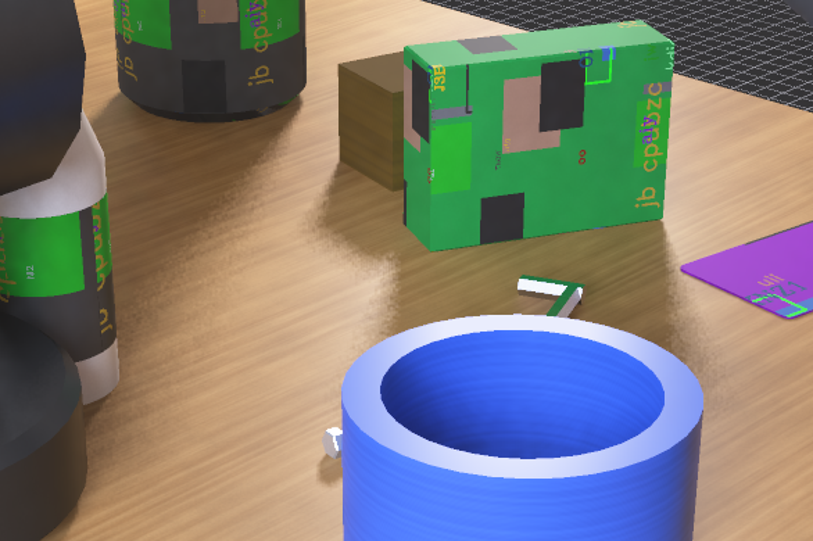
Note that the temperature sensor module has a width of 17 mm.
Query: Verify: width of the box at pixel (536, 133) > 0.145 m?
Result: nope
